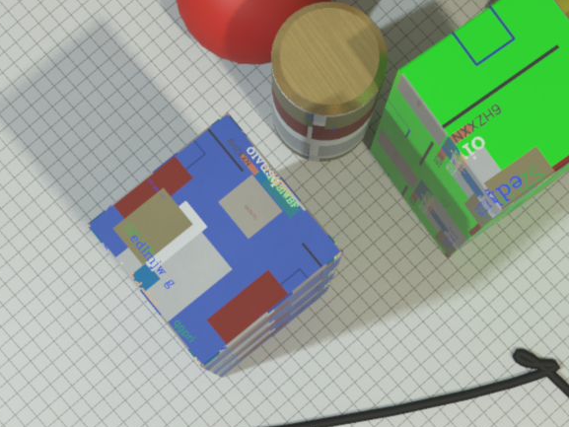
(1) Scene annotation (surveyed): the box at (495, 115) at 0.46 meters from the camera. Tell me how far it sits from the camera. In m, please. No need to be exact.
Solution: 0.46
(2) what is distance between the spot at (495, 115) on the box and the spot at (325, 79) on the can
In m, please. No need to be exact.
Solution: 0.07
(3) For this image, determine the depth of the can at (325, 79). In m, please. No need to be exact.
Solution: 0.51
